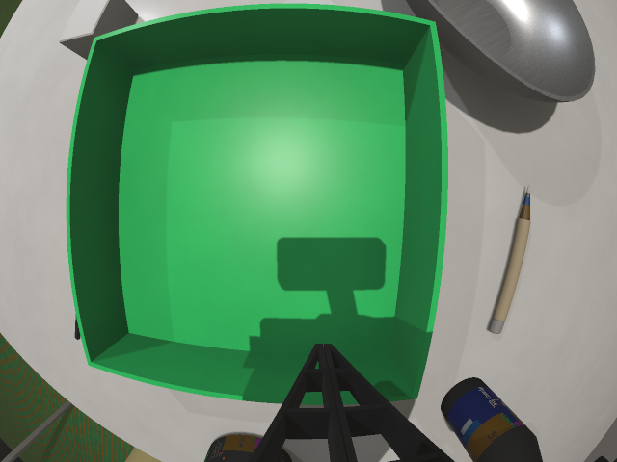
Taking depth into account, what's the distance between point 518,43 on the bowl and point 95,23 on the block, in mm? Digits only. 326
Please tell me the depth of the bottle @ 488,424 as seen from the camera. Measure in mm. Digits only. 126
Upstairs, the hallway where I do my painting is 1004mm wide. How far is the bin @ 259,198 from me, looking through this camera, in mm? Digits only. 162
